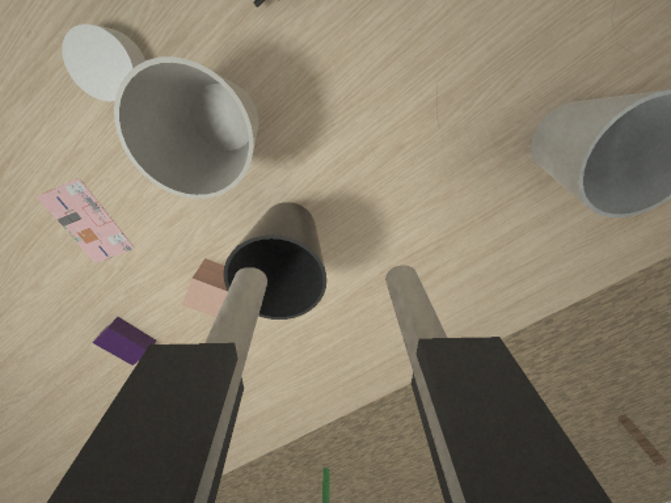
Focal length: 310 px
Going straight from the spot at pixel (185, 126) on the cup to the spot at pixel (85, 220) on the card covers 16.5 cm.
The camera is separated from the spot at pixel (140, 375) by 7.9 cm.
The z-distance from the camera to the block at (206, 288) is 33.3 cm.
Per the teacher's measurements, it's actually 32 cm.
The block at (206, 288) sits 32 cm from the camera.
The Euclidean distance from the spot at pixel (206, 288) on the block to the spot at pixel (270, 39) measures 23.2 cm.
